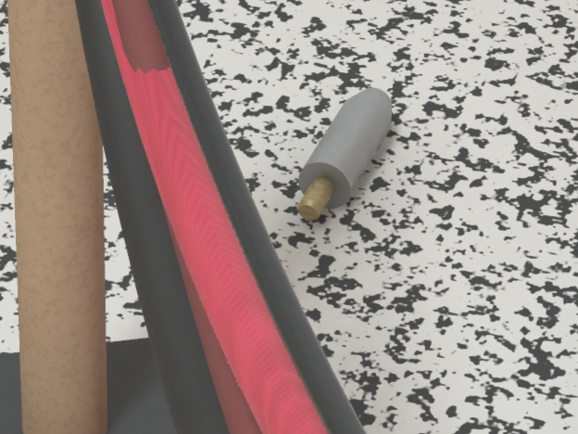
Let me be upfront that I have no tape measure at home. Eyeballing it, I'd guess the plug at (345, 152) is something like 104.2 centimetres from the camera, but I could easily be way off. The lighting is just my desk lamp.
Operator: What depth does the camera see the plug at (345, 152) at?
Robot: 77.5 centimetres.
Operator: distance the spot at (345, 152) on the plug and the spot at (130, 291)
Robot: 6.1 centimetres.
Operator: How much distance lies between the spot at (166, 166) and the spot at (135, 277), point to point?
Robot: 3.3 centimetres.
